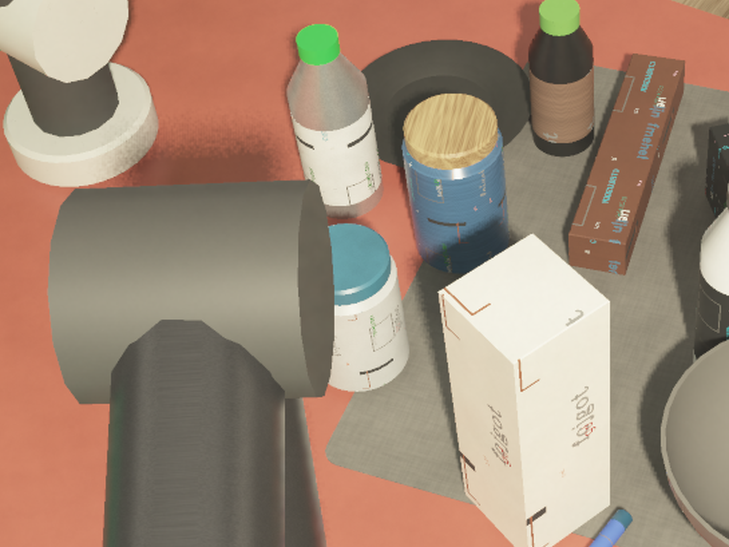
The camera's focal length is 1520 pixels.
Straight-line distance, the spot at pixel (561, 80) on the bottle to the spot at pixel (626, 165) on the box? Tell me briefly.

Around 81 millimetres, point to point.

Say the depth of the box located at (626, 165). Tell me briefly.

Depth: 1141 millimetres.

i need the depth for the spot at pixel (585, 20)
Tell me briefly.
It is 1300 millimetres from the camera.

The camera is 1300 millimetres from the spot at pixel (585, 20).

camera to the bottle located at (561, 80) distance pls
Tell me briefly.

1134 millimetres.

